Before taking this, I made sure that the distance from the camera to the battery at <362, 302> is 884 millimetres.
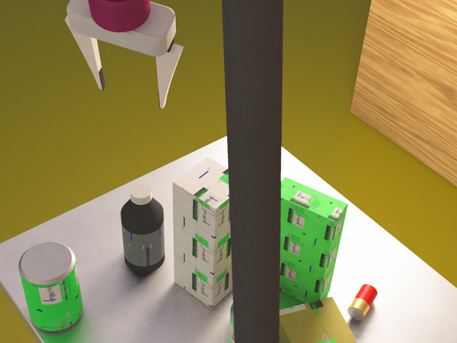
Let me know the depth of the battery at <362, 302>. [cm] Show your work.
Depth = 88.4 cm (your figure)
So the depth is 88.4 cm.
